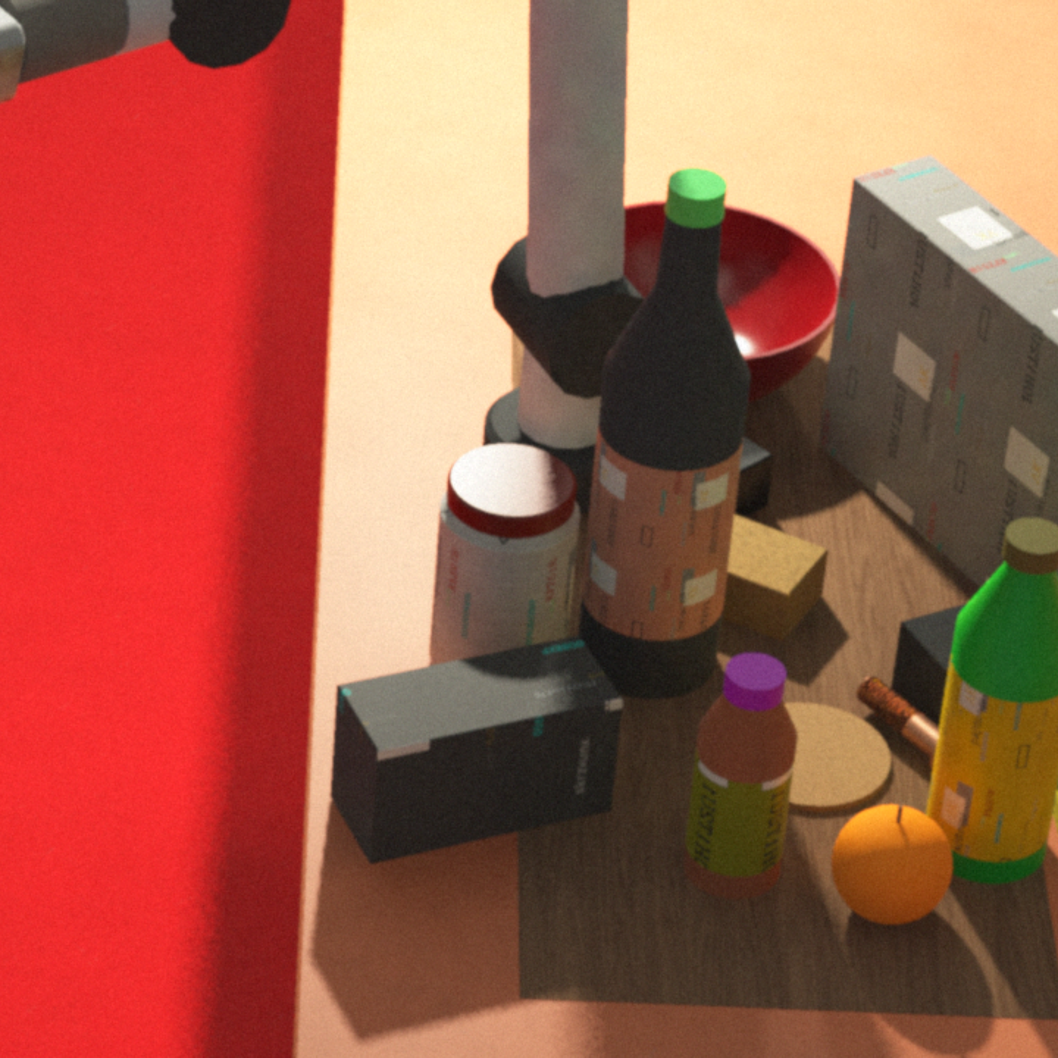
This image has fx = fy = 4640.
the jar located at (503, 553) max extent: 11 cm.
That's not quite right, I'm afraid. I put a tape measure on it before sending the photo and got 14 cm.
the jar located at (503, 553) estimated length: 14 cm.
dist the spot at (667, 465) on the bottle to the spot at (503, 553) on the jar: 13 cm.
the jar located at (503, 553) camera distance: 312 cm.
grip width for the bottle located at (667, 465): 10 cm.
